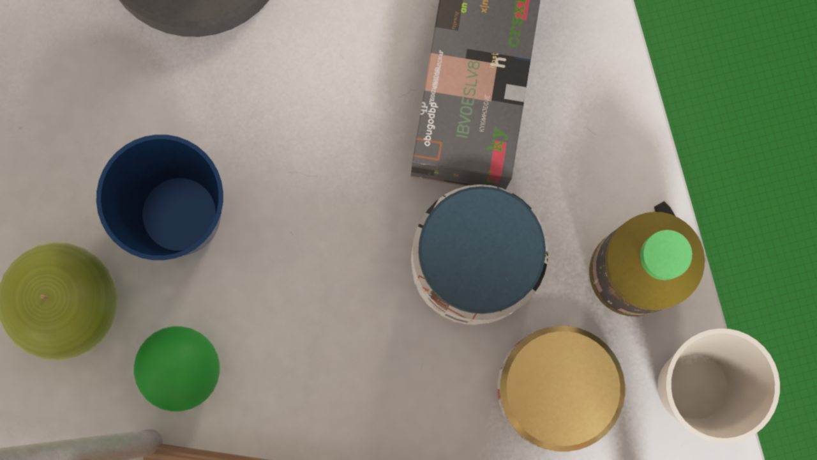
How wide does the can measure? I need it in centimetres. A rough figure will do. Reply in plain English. Edge to edge, the can spans 9 centimeters.
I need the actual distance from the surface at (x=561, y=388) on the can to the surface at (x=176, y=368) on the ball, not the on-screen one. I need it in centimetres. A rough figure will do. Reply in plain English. Measured point to point, the surface at (x=561, y=388) on the can and the surface at (x=176, y=368) on the ball are 26 centimeters apart.
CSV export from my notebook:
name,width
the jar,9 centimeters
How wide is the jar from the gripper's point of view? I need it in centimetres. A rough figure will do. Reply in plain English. In reality, the jar is 9 centimeters wide.
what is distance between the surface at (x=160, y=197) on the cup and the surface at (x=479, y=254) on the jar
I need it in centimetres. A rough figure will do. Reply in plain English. The segment joining the surface at (x=160, y=197) on the cup and the surface at (x=479, y=254) on the jar has a length of 25 centimeters.
